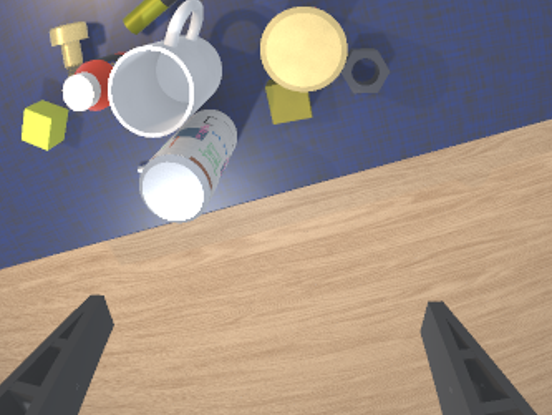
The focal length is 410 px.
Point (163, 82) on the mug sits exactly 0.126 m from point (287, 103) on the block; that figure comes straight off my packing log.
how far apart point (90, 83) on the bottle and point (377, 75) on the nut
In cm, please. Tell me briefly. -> 24.6 cm
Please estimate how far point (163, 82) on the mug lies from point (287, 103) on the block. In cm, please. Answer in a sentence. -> It's 12.6 cm.
